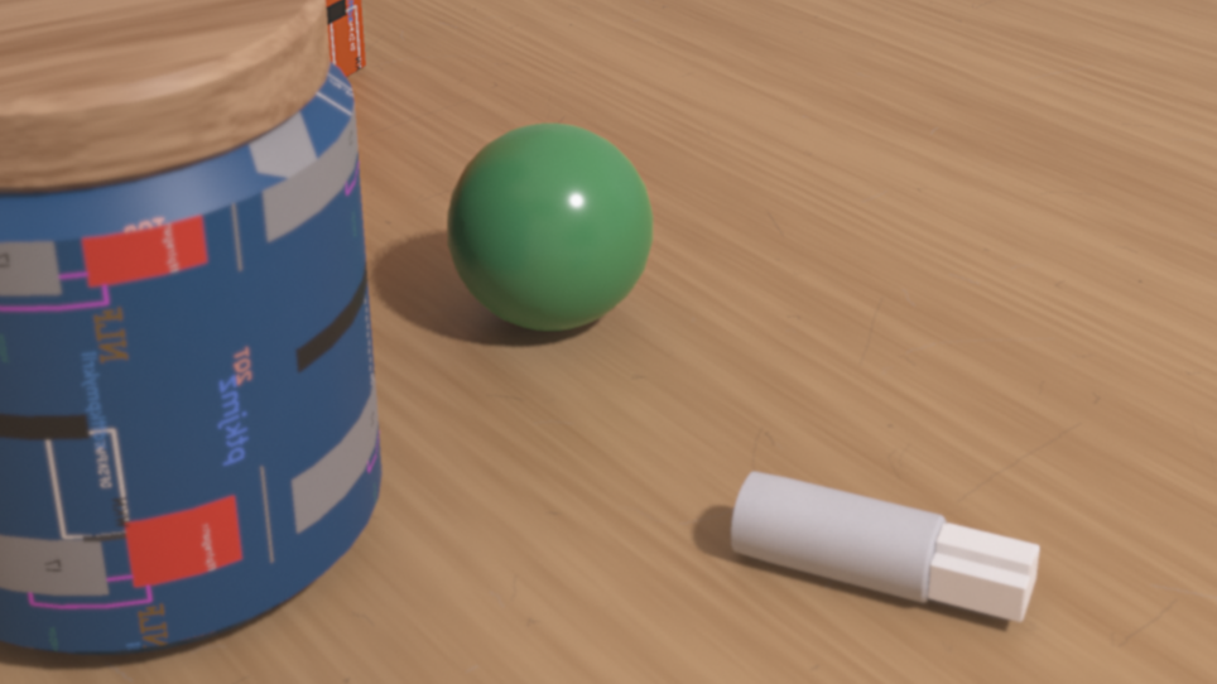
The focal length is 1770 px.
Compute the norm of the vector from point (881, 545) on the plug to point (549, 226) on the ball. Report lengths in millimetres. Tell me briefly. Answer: About 93 mm, straight-line.
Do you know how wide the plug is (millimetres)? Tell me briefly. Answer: About 14 mm.
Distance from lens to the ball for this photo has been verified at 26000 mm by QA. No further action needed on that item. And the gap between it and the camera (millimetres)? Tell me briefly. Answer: Roughly 346 mm. The 26000 mm figure must have the wrong number or unit.
